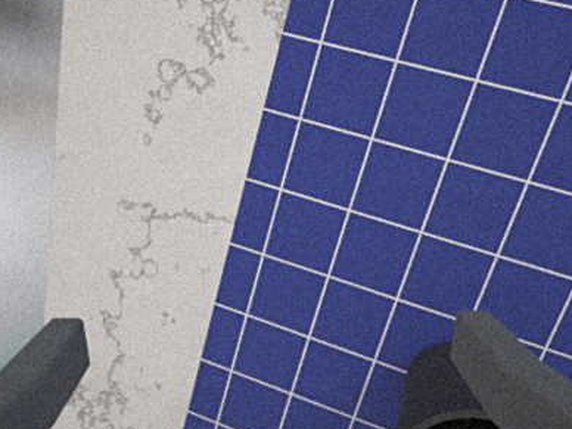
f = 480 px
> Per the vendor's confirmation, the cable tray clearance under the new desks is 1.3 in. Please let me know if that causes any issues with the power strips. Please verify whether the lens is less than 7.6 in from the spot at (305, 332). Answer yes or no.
no
